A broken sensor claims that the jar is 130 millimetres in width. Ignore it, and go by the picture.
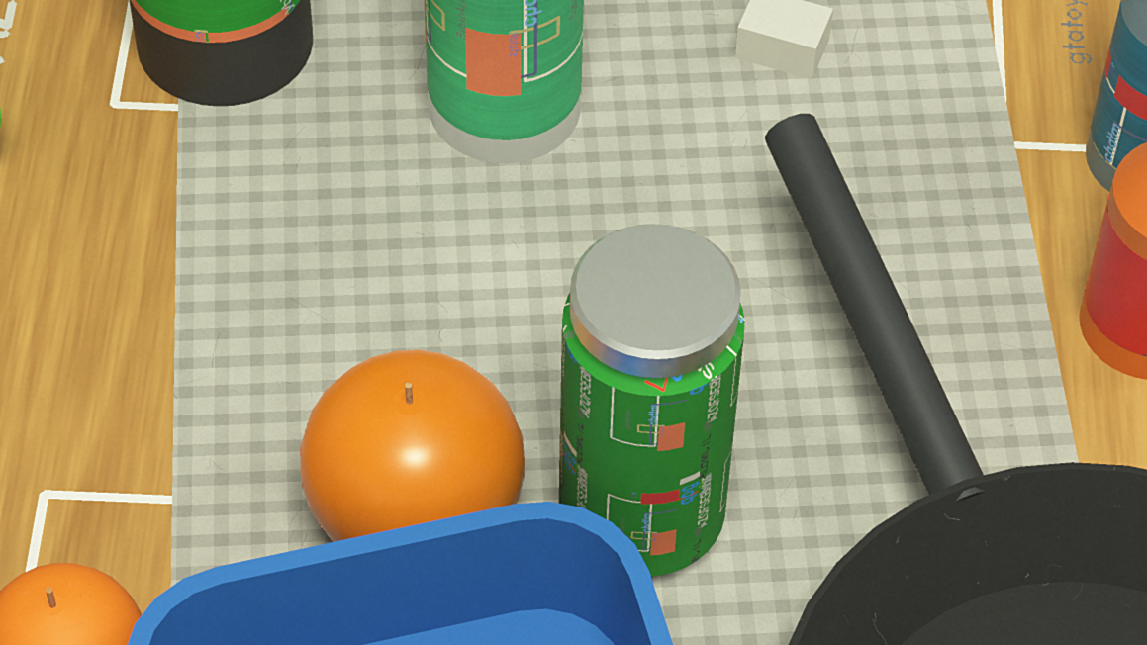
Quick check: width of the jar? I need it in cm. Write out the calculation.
Distance from the camera ~ 103.3 cm
Edge pixels: (561, 390), (735, 407)
Size in pixels = sqrt((735 - 561)**2 + (407 - 390)**2) = 175 px
Focal length ~ 2900 px
Physical size = distance from the camera * size in pixels / focal length = 103.3 * 175 / 2900 = 6.2 cm
